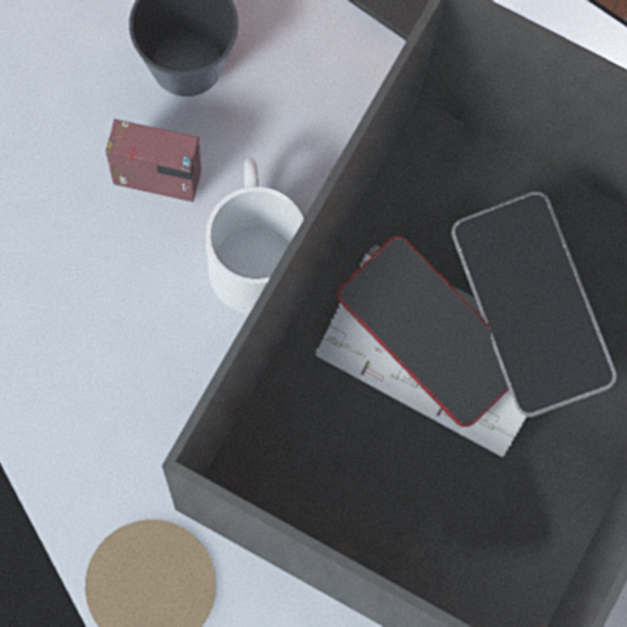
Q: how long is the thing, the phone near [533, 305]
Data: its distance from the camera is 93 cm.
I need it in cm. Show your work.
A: Distance from the camera ≈ 93.0 cm (as stated)
Edge pixels: (496, 205), (570, 402)
Span in the image = sqrt((570 - 496)^2 + (402 - 205)^2) = 210 px
Focal length ≈ 1730 px
Physical span = distance from the camera * span in the image / focal length = 93.0 * 210 / 1730 = 11.3 cm
